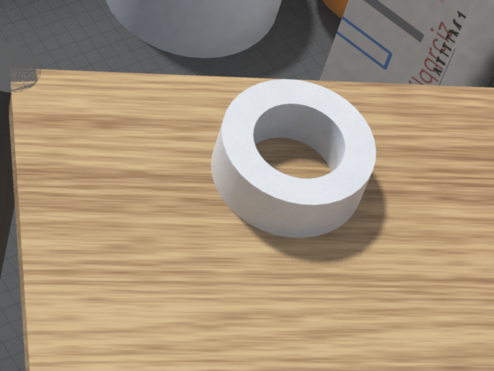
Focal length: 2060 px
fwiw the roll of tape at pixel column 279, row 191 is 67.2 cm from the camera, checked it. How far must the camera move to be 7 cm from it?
60.2 cm
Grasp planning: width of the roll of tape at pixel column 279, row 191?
About 5.2 cm
